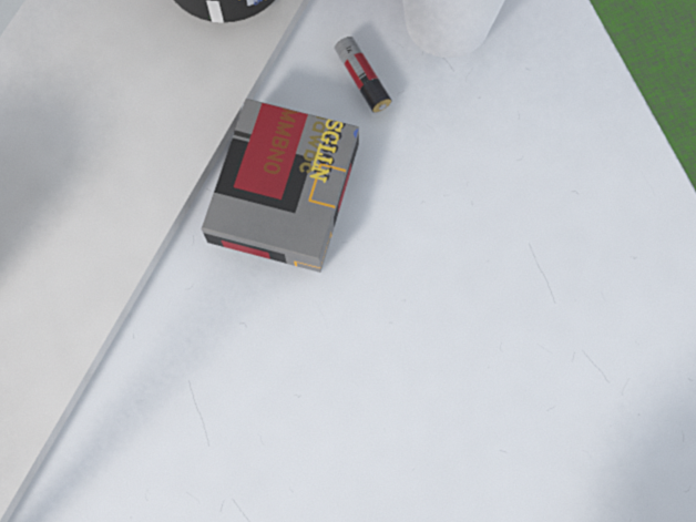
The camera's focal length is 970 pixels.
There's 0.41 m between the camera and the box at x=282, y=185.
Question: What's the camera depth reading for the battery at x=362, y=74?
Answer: 0.436 m

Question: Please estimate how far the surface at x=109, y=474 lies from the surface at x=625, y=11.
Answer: 0.894 m

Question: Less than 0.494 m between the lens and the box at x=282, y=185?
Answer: yes

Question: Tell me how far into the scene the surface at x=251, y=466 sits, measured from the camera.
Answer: 0.395 m

